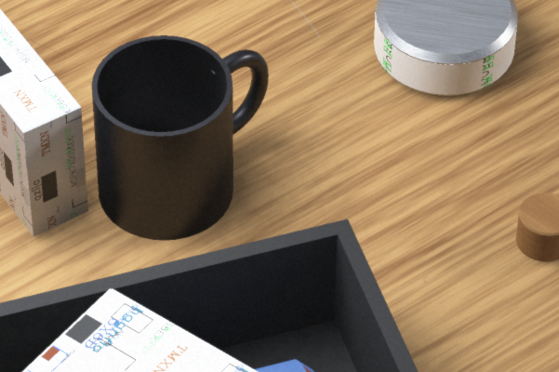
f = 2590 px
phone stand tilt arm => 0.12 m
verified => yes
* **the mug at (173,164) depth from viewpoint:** 1.4 m
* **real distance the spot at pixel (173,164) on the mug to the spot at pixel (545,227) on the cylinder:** 0.2 m
